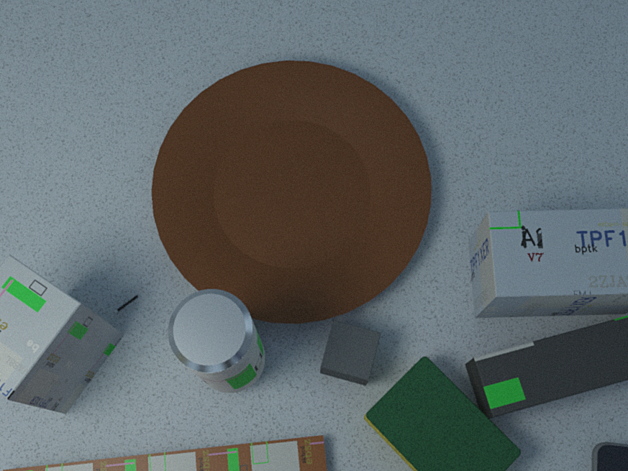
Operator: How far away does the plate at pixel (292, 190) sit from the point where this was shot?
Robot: Roughly 656 mm.
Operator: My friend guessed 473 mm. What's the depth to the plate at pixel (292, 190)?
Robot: Roughly 656 mm.
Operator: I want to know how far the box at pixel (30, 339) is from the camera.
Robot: Roughly 502 mm.
